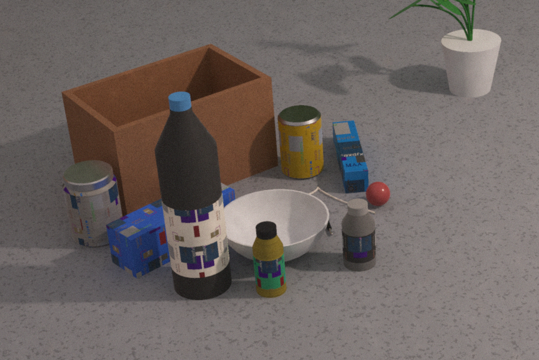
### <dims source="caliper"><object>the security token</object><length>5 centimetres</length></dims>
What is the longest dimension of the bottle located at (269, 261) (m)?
0.12

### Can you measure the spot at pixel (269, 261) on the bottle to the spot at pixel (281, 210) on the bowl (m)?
0.21

